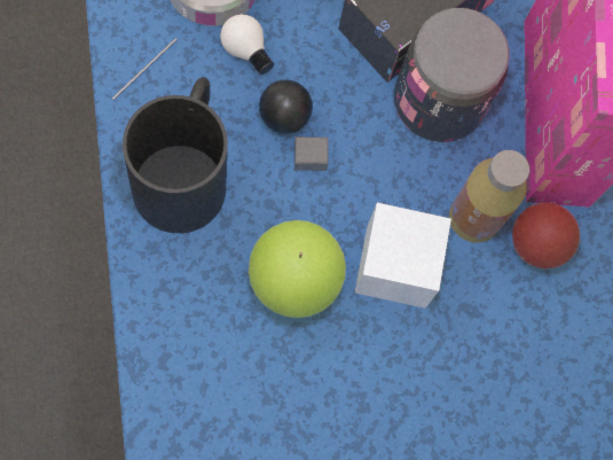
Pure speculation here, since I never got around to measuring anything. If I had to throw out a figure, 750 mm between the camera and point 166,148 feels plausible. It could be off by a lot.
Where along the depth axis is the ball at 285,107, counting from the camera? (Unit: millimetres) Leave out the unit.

987

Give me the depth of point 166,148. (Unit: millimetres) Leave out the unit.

1012

